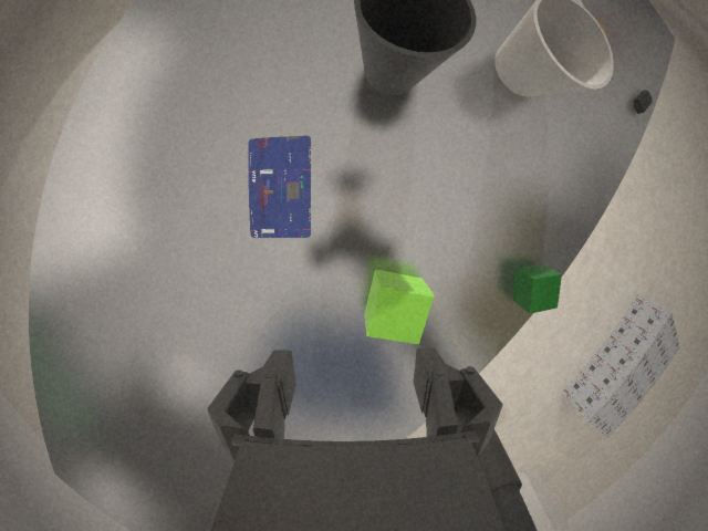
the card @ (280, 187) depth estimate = 23.6 centimetres.
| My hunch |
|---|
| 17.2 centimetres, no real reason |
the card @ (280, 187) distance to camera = 23.6 centimetres.
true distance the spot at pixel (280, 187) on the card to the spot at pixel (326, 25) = 15.2 centimetres.
